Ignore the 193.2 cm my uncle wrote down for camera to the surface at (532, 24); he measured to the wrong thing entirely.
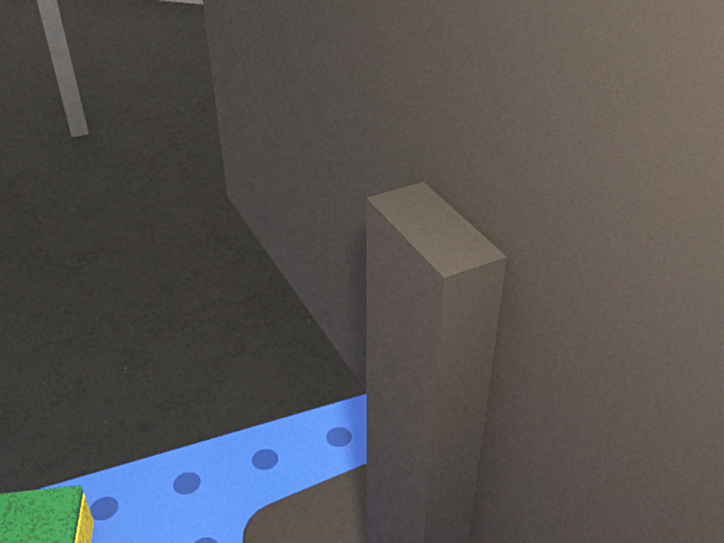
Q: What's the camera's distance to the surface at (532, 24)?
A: Roughly 22.2 cm.
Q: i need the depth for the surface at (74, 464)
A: Roughly 138 cm.
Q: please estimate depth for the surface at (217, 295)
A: Roughly 174.7 cm.
